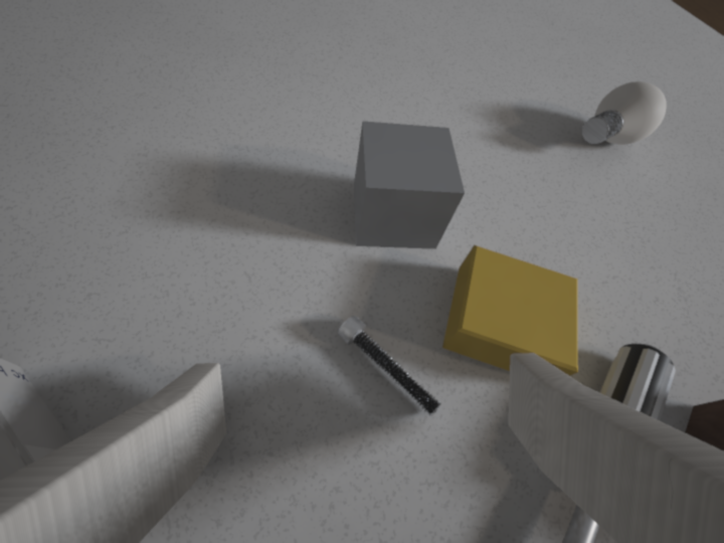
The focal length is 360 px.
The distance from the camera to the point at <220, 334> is 127 mm.
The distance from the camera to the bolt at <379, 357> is 123 mm.
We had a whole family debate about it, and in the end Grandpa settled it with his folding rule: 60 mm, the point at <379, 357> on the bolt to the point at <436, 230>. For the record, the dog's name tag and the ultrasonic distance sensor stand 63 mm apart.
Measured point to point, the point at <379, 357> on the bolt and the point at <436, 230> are 60 mm apart.
